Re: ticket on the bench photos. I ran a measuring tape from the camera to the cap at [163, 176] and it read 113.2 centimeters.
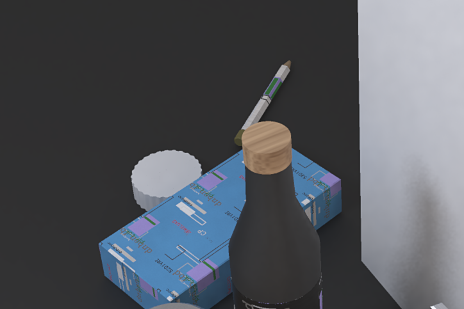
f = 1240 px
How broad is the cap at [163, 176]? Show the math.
Depth = 113.2 cm (given)
Opposite edges: (133, 192), (190, 155)
Span in pixels = √((190 - 133)² + (192 - 155)²) = 68 px
Actual span = depth · span in pixels / focal length = 113.2 · 68 / 1240 = 6.2 cm
